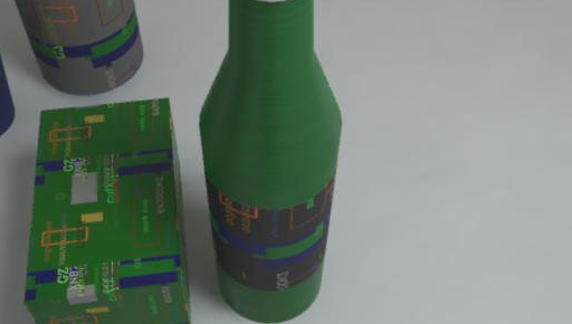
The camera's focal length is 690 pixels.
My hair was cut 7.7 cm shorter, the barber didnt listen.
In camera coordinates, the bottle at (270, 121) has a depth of 25.7 cm.
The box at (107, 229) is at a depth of 34.1 cm.
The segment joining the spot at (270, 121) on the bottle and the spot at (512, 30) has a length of 33.5 cm.
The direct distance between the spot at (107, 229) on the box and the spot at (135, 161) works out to 4.3 cm.
